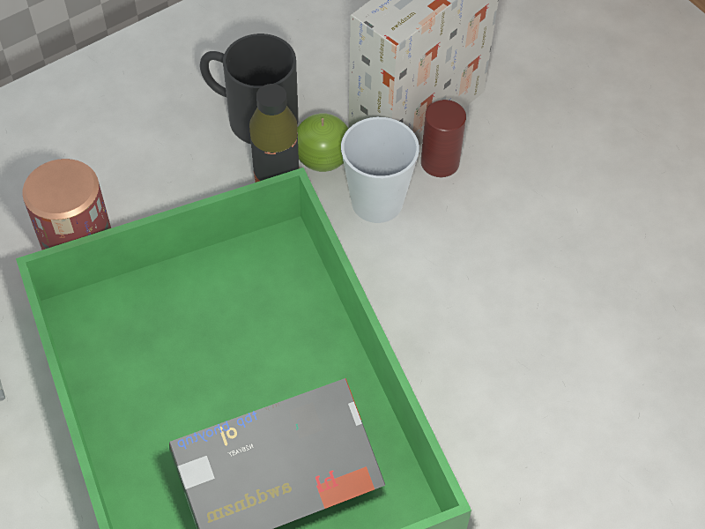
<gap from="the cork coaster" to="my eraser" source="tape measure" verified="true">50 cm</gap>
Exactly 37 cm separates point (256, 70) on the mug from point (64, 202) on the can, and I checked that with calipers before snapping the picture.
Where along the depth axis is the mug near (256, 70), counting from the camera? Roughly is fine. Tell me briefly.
166 cm from the camera.
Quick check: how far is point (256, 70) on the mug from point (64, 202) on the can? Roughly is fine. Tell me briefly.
The answer is 37 cm.
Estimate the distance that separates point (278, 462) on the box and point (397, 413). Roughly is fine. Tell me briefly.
Straight line: 19 cm.
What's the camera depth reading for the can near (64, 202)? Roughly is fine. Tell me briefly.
The camera is 143 cm from the can near (64, 202).
